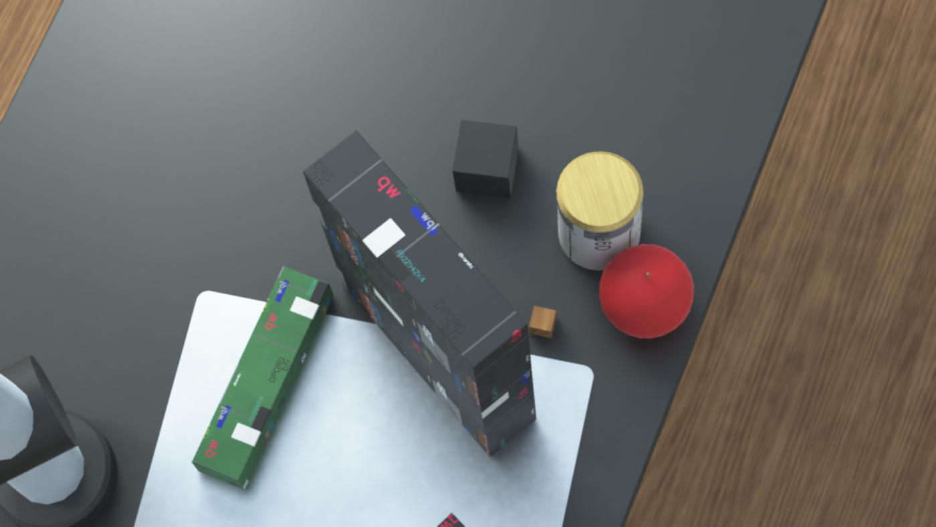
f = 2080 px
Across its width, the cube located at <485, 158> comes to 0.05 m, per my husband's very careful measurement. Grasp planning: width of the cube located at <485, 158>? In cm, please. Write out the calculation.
Real size ~ 5.0 cm (given)
There's nothing to calculate: the width is 5.0 cm.
